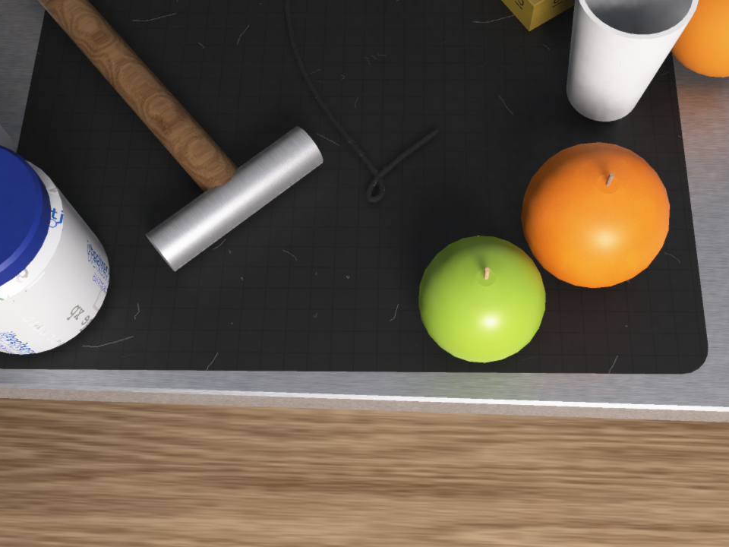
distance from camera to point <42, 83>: 23 inches
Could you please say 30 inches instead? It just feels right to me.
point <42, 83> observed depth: 23 inches
